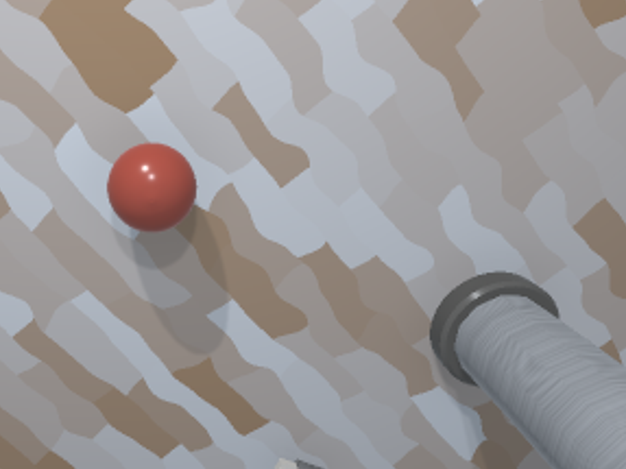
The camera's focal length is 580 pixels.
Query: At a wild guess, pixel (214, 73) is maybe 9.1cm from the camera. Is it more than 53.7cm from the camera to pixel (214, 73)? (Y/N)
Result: N
